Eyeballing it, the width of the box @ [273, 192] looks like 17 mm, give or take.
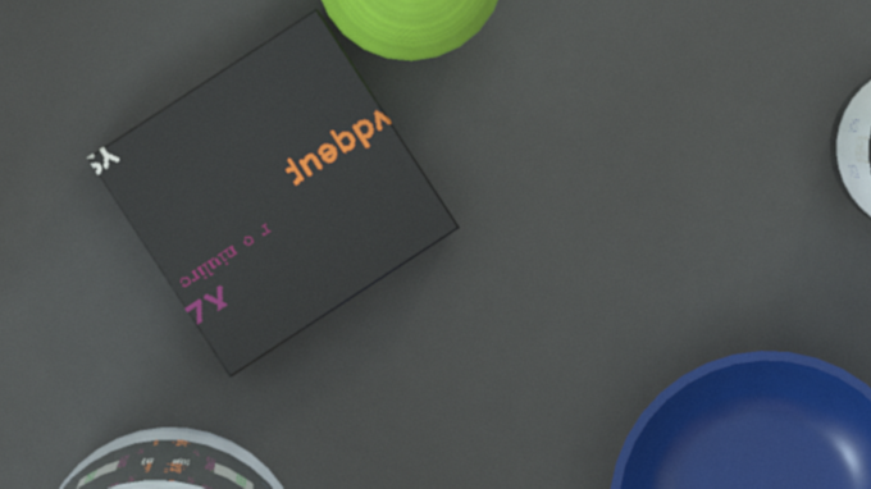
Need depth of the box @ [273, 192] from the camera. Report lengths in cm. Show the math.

Physical size: about 8.8 cm
Endpoints: (159, 267), (388, 118)
Apparent size = sqrt((388 - 159)^2 + (267 - 118)^2) = 273 px
Focal length: about 3410 px
Depth = focal length * physical size / apparent size = 3410 * 8.8 / 273 = 109.9 cm
